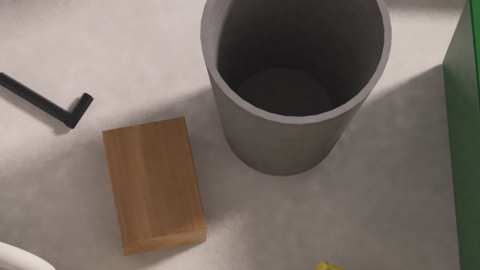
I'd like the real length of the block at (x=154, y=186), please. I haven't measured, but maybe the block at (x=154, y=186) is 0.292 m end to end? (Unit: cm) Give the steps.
Distance from the camera: about 85.2 cm
Endpoints: (143, 123), (166, 248)
Span in pixels = sqrt((166 - 143)^2 + (248 - 123)^2) = 127 px
Focal length: about 1880 px
True span = distance from the camera * span in pixels / focal length = 85.2 * 127 / 1880 = 5.8 cm
